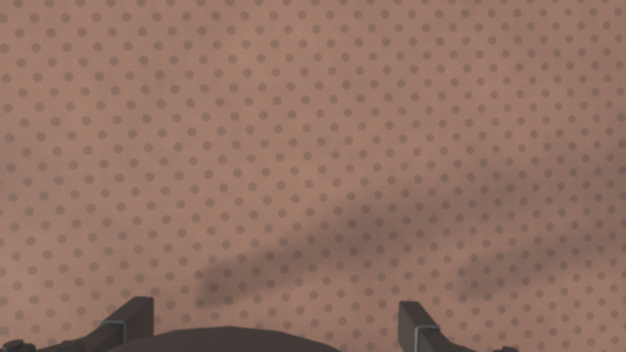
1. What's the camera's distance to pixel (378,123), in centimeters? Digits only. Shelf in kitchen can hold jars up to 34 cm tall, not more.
15.6
